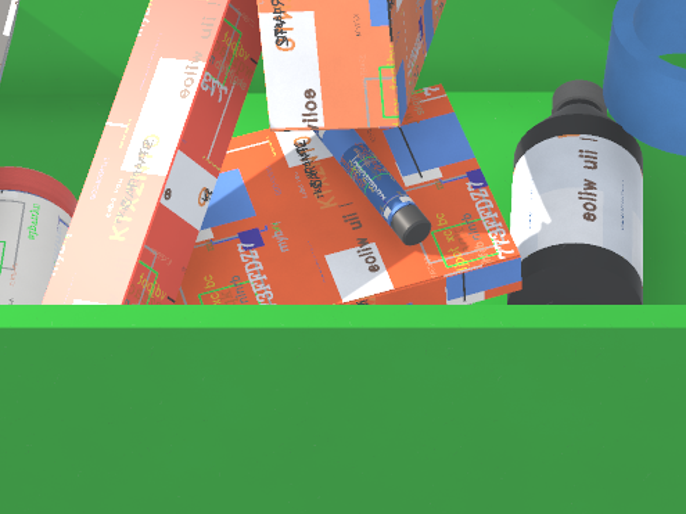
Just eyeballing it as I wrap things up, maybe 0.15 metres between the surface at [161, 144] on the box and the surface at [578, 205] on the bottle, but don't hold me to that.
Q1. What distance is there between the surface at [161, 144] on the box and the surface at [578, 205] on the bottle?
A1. approx 0.25 metres

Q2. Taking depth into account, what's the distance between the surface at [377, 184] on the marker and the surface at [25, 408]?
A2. About 0.2 metres.

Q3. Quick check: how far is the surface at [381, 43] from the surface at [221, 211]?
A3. Straight line: 0.12 metres.

